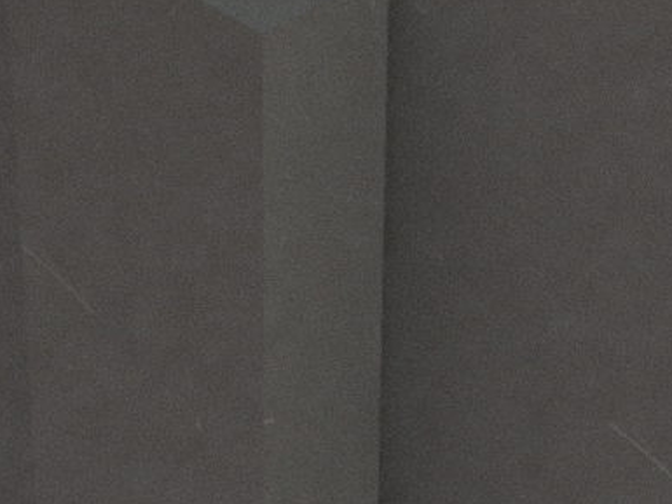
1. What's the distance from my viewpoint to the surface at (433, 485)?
55.2 cm
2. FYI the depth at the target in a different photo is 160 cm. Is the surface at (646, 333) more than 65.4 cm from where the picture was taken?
no
